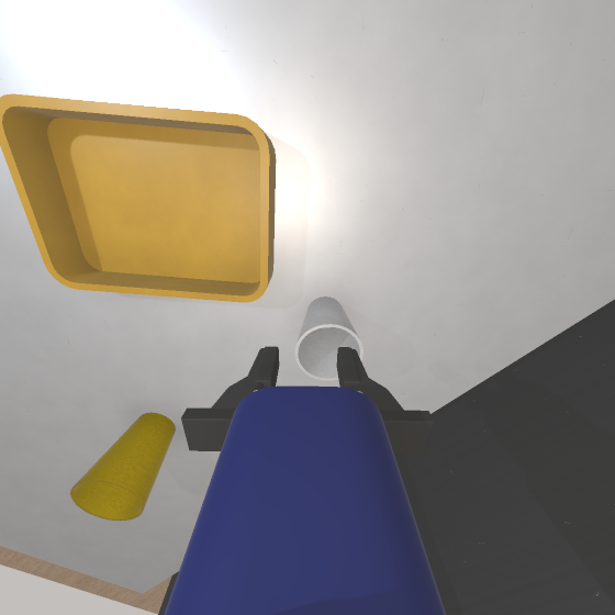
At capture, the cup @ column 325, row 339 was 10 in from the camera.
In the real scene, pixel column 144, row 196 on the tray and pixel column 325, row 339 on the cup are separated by 8 in, point to point.
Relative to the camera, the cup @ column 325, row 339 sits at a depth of 10 in.
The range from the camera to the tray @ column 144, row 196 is 8.6 in.
